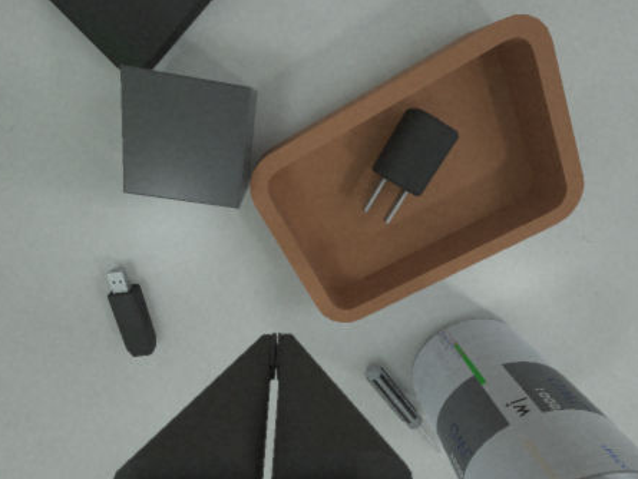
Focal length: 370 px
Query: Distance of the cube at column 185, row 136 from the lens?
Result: 0.136 m
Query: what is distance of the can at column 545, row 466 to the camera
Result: 0.137 m
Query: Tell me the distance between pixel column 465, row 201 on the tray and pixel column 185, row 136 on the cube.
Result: 0.143 m
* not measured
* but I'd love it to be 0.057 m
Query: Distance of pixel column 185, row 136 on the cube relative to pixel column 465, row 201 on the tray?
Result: 0.143 m
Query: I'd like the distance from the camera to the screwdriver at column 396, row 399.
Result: 0.232 m
